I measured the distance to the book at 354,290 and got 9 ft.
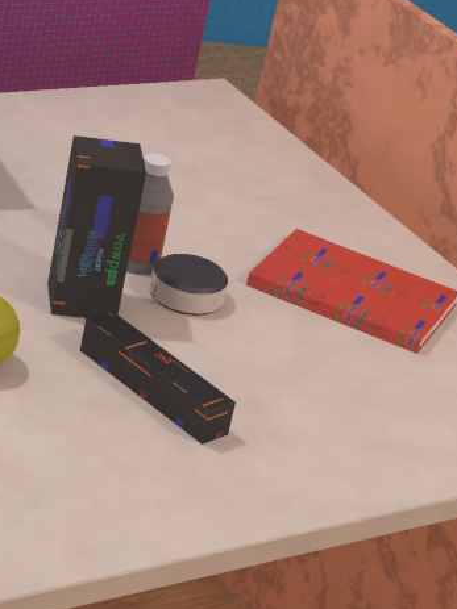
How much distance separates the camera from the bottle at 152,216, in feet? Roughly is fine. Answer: The camera is separated from the bottle at 152,216 by 9 ft.
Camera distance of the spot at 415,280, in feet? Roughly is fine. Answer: The distance between the lens and the spot at 415,280 is 9 ft.
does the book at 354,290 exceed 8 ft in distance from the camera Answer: Yep.
